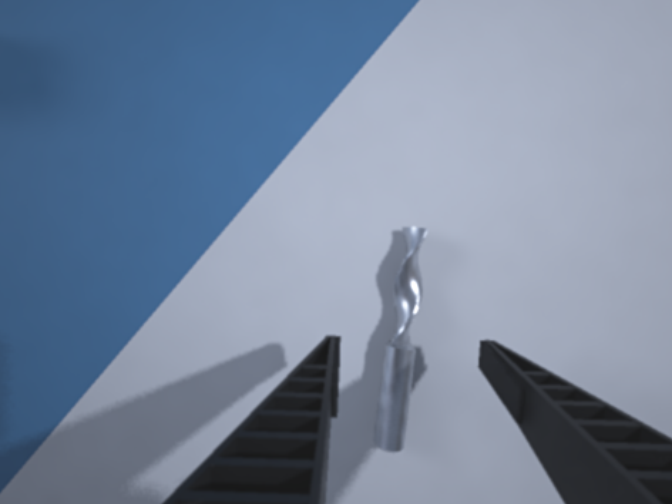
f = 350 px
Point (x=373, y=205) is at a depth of 162 millimetres.
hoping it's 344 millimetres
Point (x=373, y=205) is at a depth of 162 millimetres.
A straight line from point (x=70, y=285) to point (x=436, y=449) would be 185 millimetres long.
